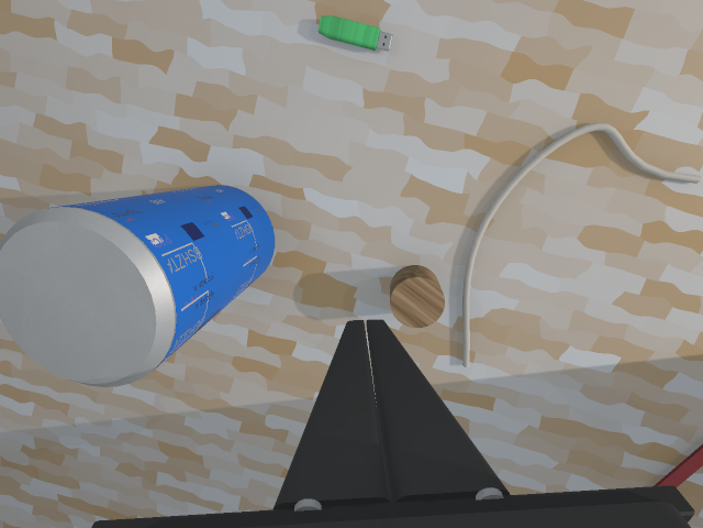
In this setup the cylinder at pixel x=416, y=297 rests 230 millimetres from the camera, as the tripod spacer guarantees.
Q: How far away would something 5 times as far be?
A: 1150 millimetres.
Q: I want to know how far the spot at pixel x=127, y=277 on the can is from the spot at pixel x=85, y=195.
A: 184 millimetres.
